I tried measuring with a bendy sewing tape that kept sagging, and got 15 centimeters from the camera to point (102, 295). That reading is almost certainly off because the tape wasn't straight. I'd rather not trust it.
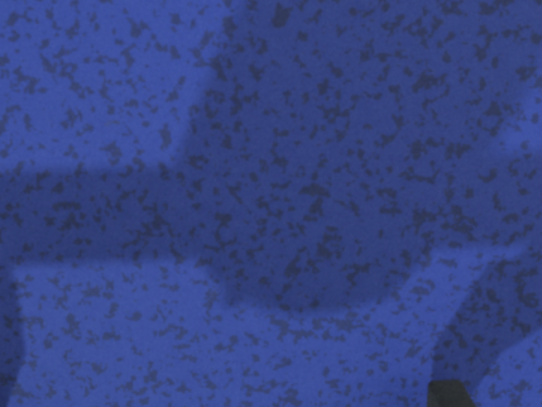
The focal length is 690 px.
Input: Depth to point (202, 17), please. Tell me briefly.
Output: The camera is 14.6 centimeters from point (202, 17).
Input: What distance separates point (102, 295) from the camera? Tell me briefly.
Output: 16.3 centimeters.
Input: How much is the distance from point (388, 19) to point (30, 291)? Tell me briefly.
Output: Roughly 10.2 centimeters in a straight line.
